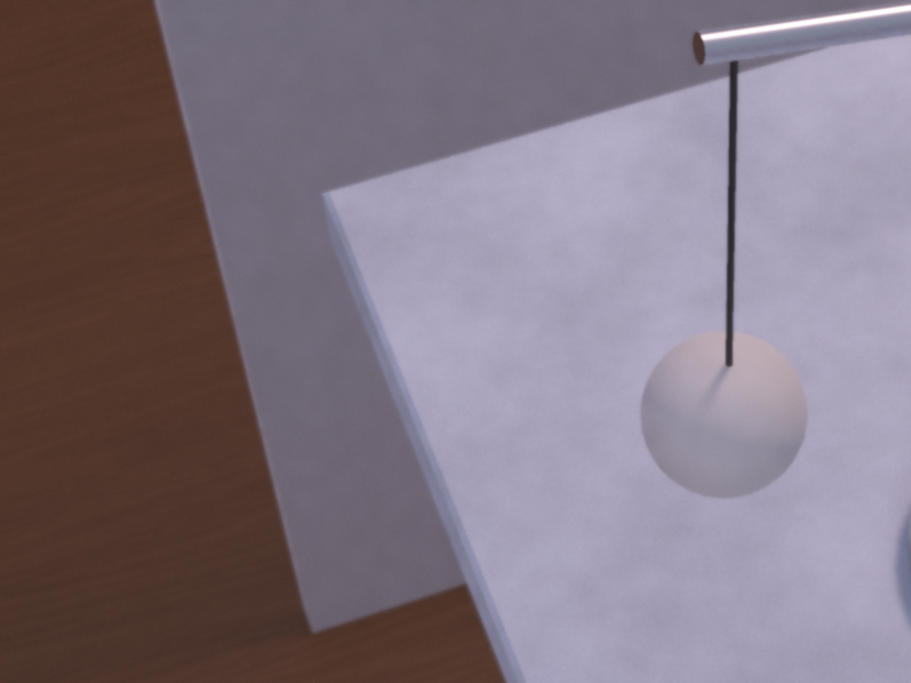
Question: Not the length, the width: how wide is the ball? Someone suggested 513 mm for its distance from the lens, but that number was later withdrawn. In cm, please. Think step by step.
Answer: Distance from the camera ≈ 63.7 cm
Edges: (641, 414), (807, 414)
Size in the image = 807 - 641 = 166 px
Focal length ≈ 2530 px
True size = distance from the camera · size in the image / focal length = 63.7 · 166 / 2530 = 4.2 cm
